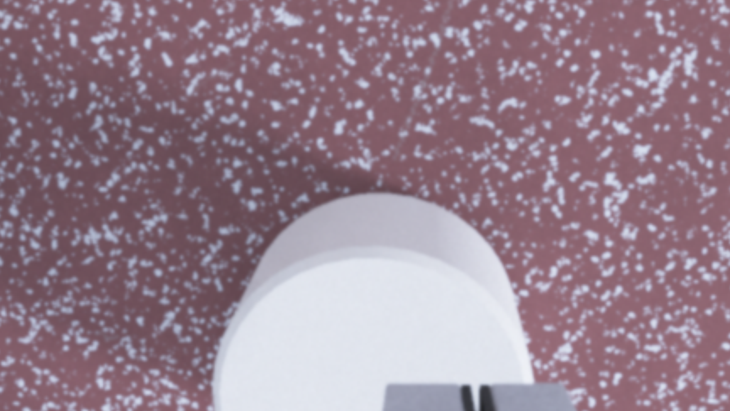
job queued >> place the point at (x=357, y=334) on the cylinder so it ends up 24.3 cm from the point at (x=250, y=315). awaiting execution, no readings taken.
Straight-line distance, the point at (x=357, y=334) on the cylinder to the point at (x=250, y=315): 1.5 cm.
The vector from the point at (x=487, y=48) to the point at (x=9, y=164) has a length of 8.1 cm.
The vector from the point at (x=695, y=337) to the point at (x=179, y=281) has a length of 8.9 cm.
